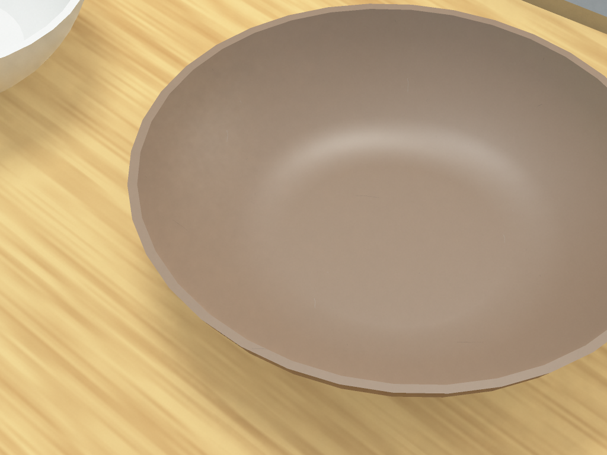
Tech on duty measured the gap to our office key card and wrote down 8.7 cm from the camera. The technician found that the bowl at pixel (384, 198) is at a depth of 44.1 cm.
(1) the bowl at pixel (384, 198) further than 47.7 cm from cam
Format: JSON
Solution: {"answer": false}
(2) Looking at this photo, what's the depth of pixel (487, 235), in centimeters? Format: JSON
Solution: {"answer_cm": 43.2}
